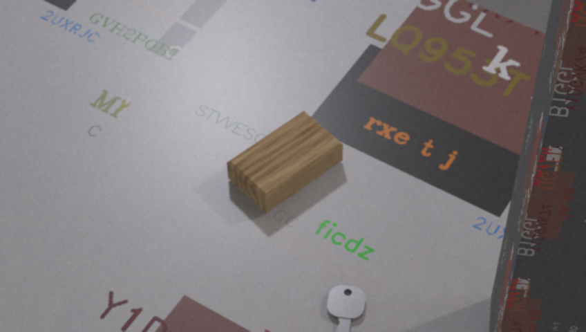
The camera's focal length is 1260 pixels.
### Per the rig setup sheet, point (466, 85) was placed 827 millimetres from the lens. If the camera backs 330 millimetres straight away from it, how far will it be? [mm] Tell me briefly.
That would be 1157 millimetres.

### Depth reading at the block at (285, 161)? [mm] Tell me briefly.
Depth: 765 millimetres.

